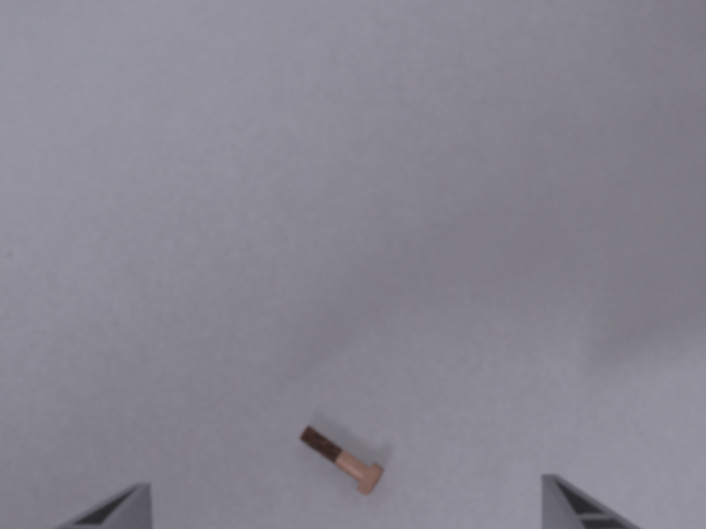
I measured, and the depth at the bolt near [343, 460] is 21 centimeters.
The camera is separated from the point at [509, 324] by 24 centimeters.
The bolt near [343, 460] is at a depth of 21 centimeters.
